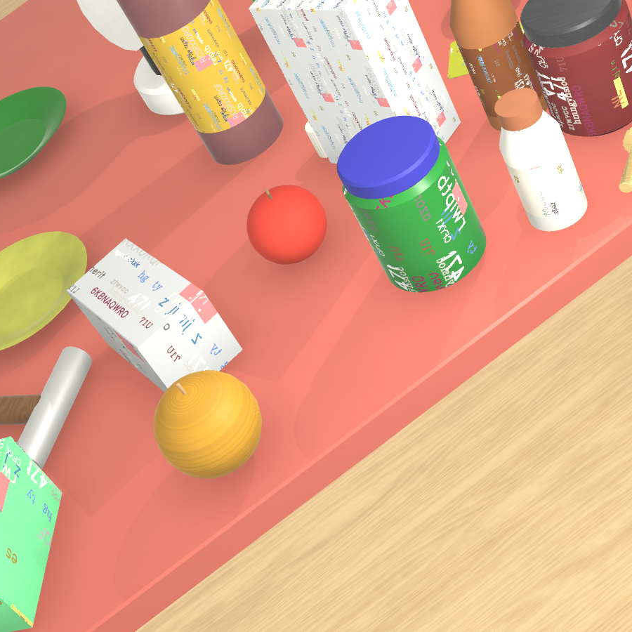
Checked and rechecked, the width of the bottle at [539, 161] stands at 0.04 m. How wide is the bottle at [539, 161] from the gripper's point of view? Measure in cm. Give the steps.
True span = 4.0 cm (your figure)
Answer: 4.0 cm
